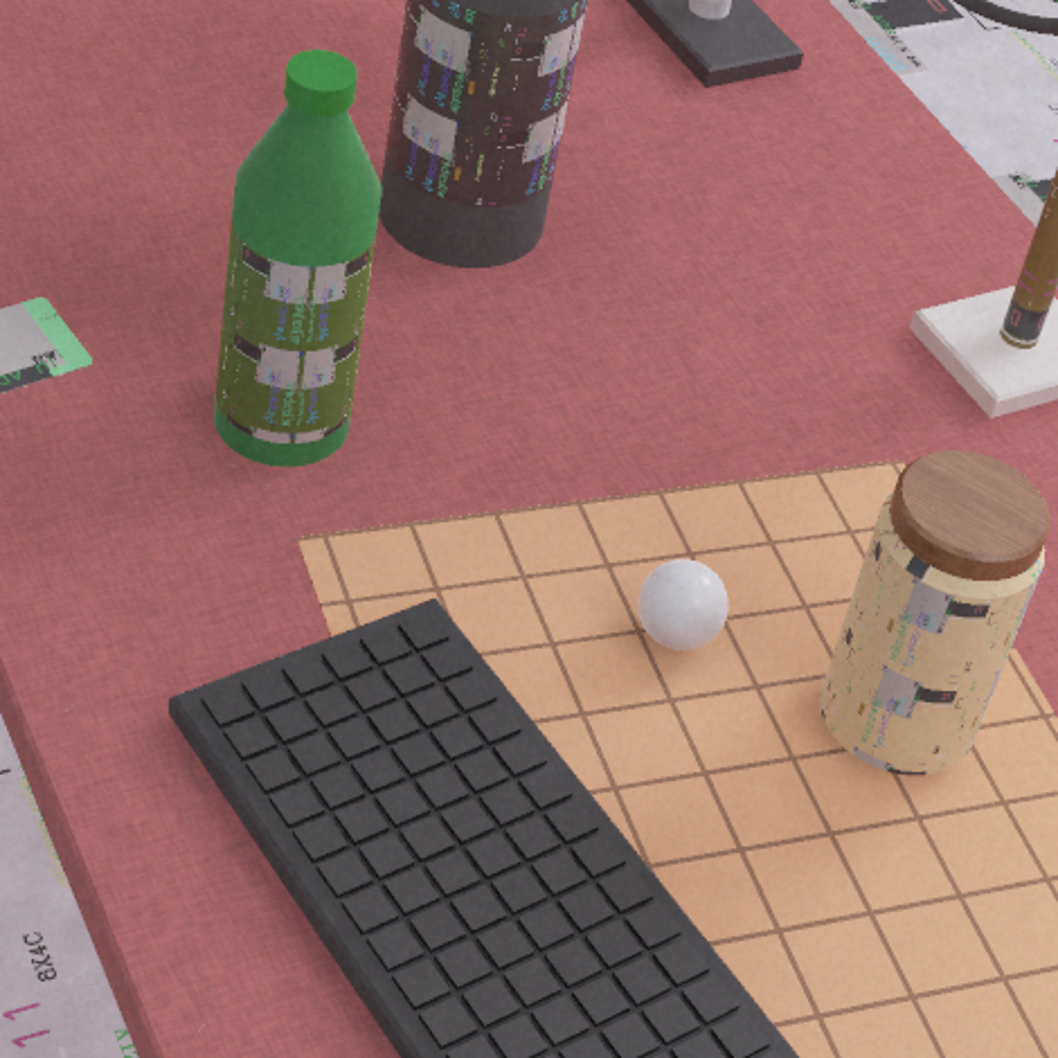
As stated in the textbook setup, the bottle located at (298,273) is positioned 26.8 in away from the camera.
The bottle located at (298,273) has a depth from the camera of 26.8 in.
